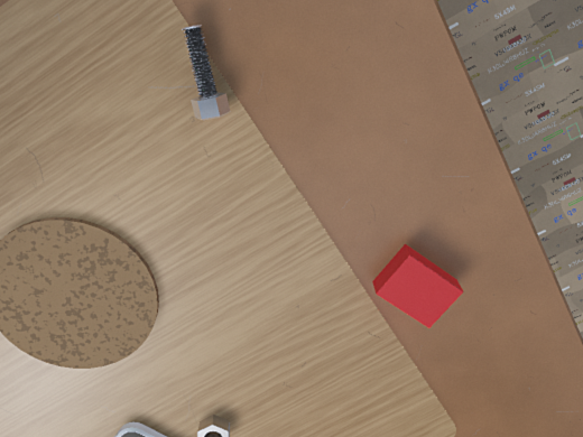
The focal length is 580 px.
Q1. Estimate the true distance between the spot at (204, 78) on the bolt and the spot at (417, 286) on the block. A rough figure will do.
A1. Roughly 16 cm in a straight line.

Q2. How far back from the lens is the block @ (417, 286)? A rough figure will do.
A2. About 32 cm.

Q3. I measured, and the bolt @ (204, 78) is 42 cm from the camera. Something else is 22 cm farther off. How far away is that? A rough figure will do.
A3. That comes to 64 cm.

